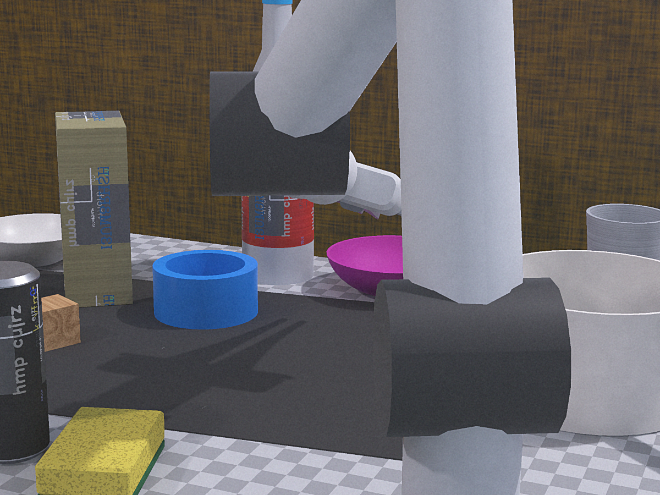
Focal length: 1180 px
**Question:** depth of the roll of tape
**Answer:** 107.5 centimeters.

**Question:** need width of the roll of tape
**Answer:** 9.7 centimeters.

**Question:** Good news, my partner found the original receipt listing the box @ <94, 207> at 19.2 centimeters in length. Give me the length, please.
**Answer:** 19.2 centimeters.

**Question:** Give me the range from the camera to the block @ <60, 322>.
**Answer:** 103.1 centimeters.

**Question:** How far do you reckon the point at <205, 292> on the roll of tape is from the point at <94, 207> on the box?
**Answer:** 14.1 centimeters.

